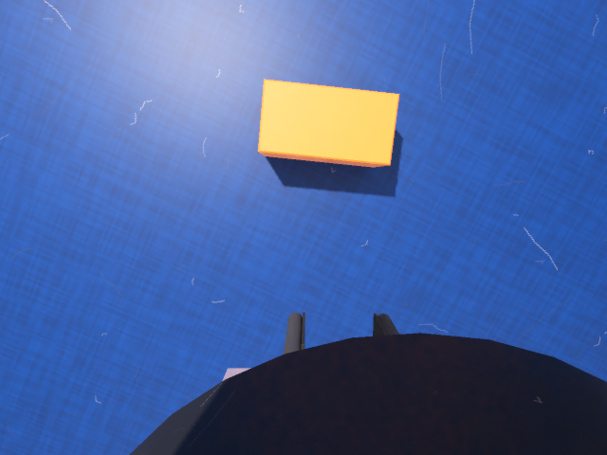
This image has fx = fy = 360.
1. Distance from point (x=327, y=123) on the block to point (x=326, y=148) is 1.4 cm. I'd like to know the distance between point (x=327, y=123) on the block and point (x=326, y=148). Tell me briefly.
No need to estimate: it's 1.4 cm.
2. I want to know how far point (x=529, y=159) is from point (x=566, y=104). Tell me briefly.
It comes to 4.5 cm.
